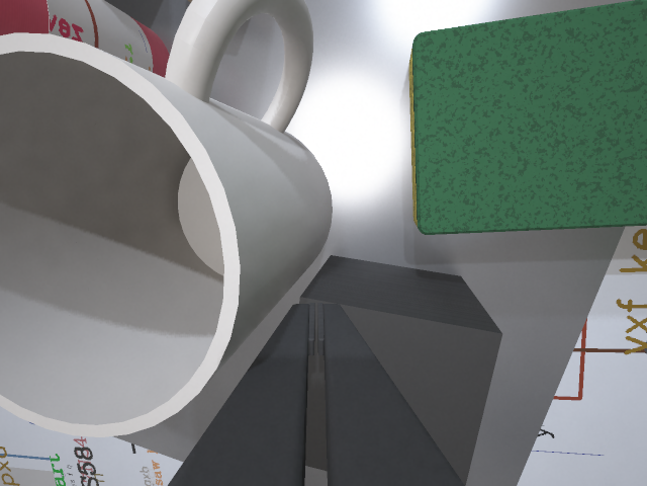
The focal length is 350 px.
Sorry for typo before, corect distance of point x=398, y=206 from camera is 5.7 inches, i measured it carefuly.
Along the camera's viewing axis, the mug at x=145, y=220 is 5.4 inches out.
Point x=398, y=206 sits 5.7 inches from the camera.
